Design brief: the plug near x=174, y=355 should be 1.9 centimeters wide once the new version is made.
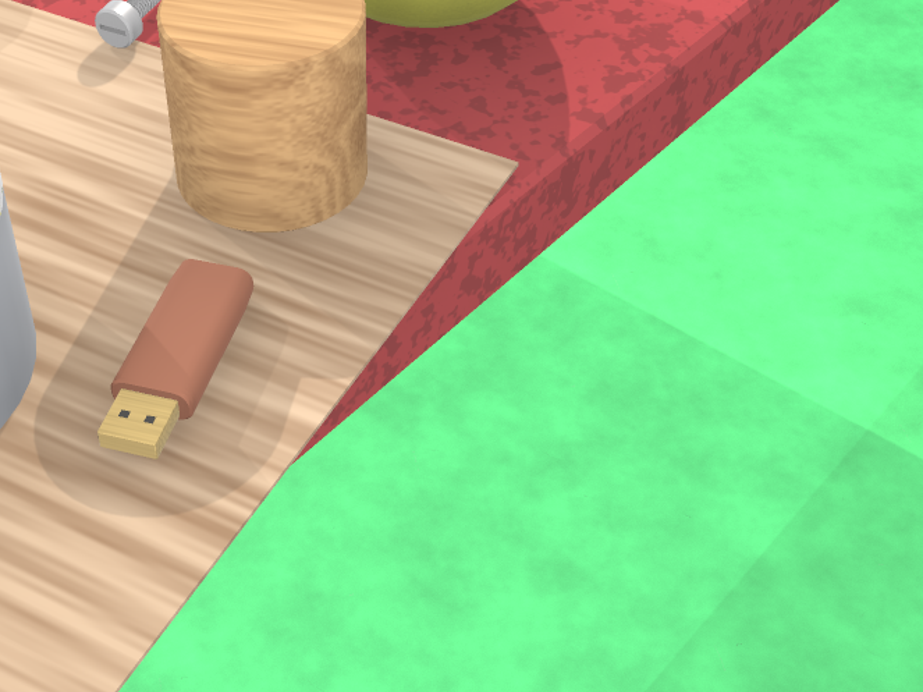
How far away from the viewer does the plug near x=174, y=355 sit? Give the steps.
Real span ≈ 1.7 cm
Edge pixels: (136, 340), (211, 377)
Span in pixels = √((211 − 136)² + (377 − 340)²) = 84 px
Focal length ≈ 1510 px
Distance = focal length × real span / span in pixels = 1510 × 1.7 / 84 = 30.6 cm
